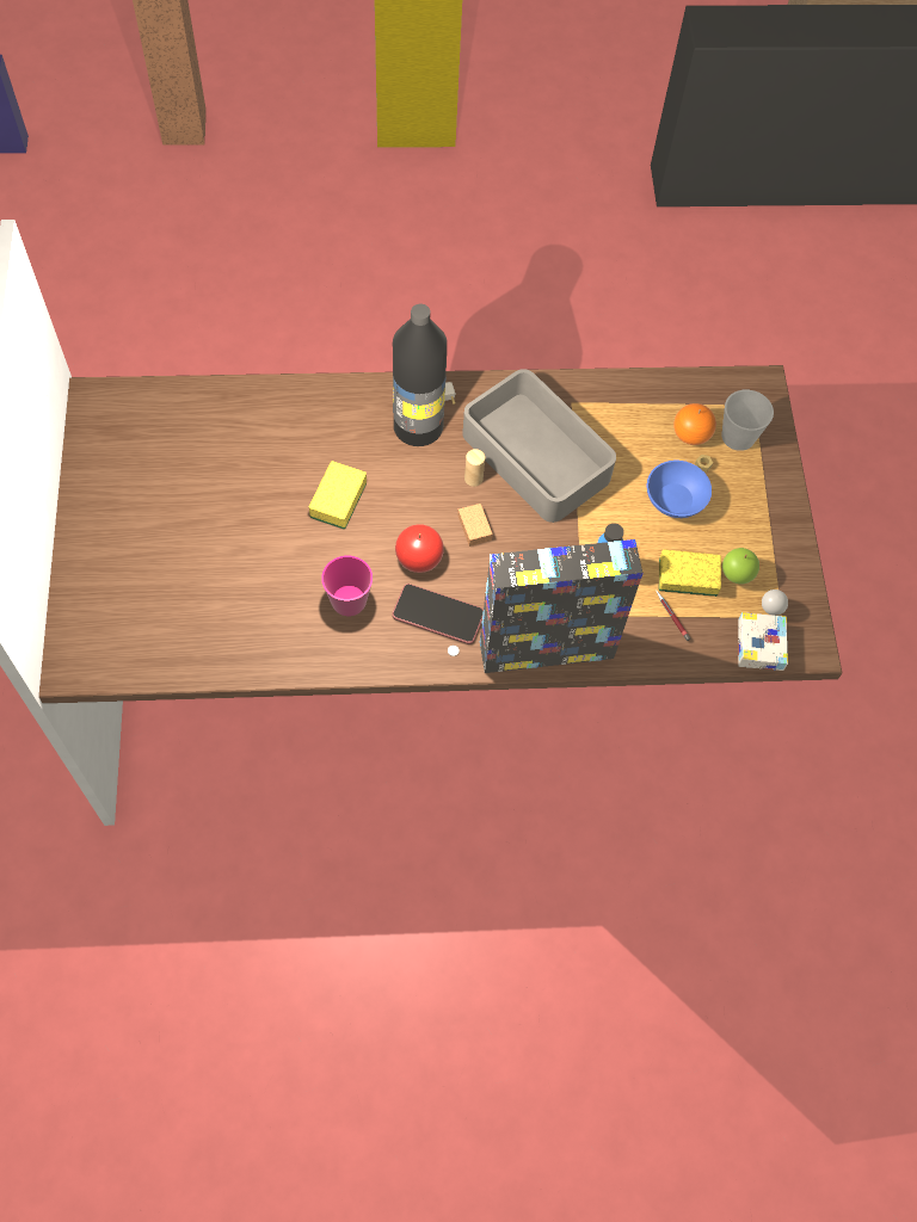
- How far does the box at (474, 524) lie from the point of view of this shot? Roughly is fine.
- 2.3 meters
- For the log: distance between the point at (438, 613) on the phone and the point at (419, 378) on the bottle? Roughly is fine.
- 0.4 meters
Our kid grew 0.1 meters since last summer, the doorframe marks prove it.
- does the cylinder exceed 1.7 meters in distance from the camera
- yes
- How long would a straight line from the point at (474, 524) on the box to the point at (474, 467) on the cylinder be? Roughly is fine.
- 0.1 meters
